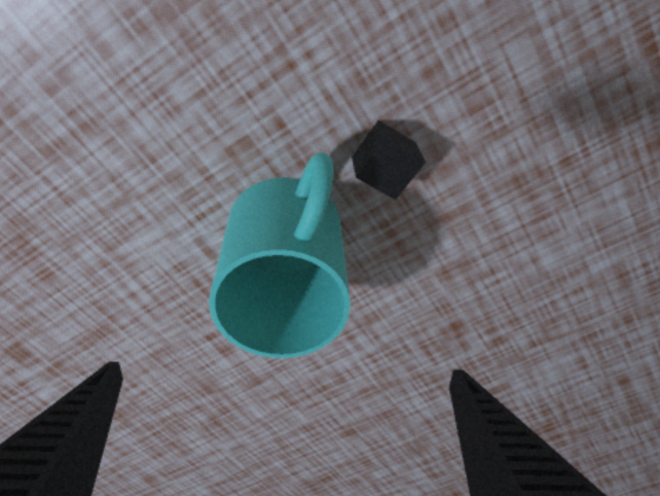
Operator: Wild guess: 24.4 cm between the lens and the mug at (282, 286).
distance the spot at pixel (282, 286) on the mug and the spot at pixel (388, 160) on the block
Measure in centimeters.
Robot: I get 11.3 cm.
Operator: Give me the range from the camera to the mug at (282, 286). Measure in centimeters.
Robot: About 33.6 cm from the camera.
